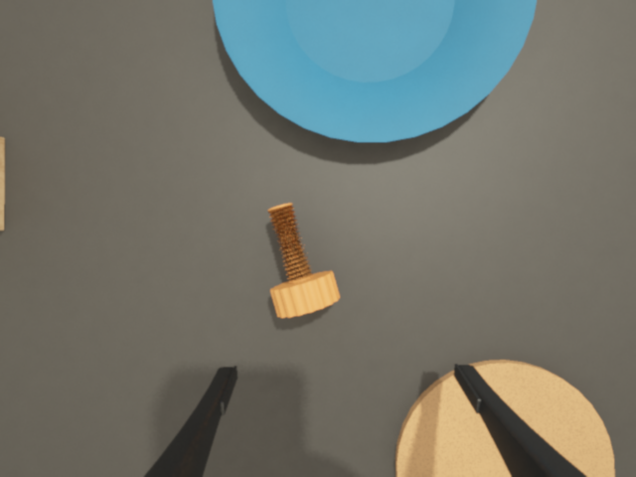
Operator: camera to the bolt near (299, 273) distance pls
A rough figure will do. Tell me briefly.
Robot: Approximately 0.15 m.
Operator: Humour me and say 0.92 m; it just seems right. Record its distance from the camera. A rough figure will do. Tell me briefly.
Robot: Maybe 0.15 m.
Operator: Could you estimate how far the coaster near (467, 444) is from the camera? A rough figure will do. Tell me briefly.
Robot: Looks like 0.16 m.
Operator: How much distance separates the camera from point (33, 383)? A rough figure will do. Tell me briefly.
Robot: Around 0.17 m.
